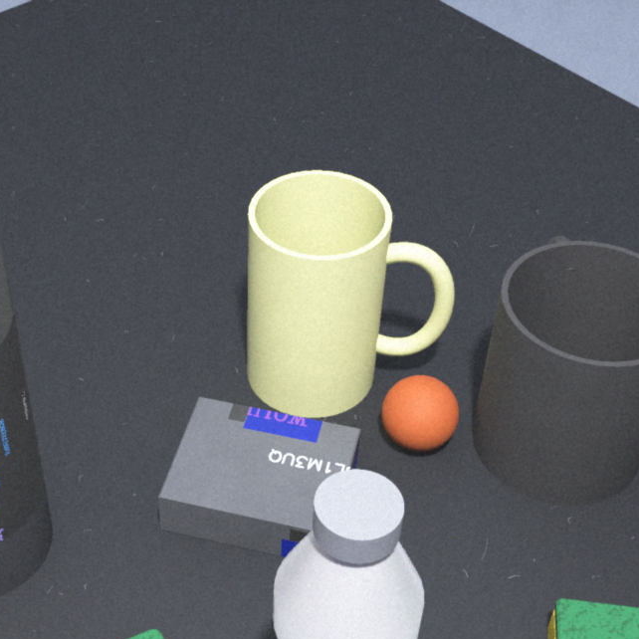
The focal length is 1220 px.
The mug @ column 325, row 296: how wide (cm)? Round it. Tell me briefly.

Something like 11cm.

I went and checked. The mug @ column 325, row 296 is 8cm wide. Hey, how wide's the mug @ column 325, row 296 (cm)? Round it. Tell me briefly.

8cm

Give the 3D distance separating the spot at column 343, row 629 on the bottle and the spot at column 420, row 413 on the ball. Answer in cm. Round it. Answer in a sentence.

I get 16cm.

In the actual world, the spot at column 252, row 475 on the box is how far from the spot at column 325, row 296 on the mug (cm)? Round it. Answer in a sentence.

I get 7cm.

